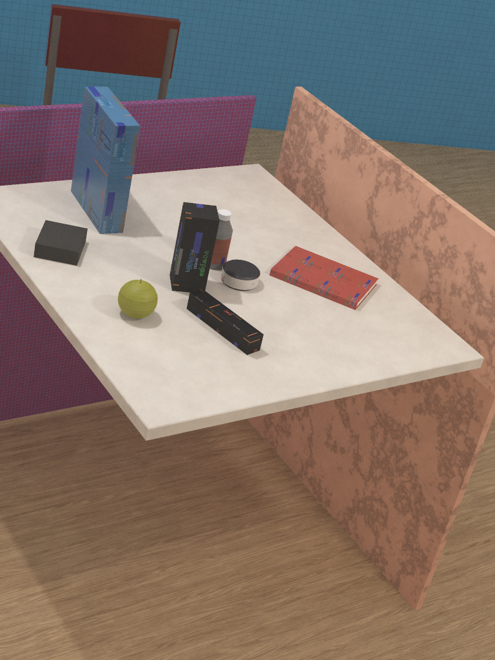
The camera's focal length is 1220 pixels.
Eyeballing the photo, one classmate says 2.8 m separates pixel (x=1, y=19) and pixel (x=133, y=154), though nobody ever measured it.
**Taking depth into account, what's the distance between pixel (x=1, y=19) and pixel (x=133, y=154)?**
2.6 m

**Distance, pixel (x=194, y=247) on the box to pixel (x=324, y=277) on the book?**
0.36 m

